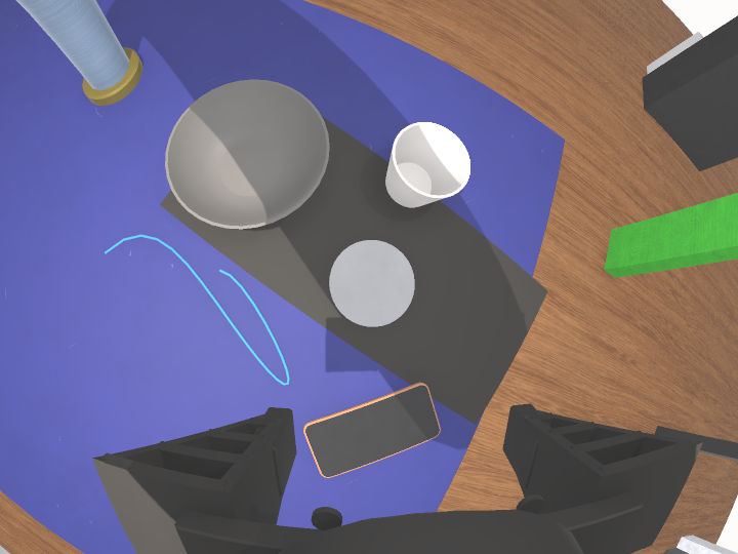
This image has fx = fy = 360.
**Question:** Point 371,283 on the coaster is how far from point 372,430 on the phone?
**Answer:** roughly 164 millimetres

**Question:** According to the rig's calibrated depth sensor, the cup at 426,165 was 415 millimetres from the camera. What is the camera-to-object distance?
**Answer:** 415 millimetres

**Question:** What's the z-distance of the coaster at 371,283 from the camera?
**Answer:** roughly 395 millimetres

